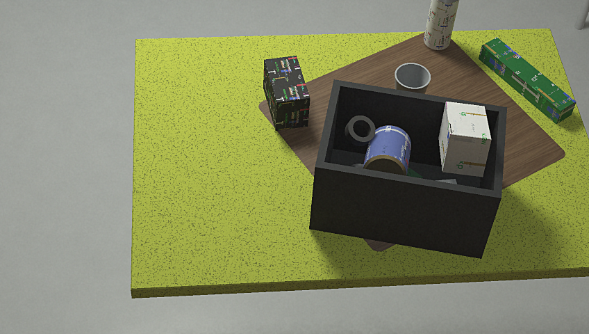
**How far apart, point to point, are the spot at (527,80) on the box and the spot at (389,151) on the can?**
Close to 43 centimeters.

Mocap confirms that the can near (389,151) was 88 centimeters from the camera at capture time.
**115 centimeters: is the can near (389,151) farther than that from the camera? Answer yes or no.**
no

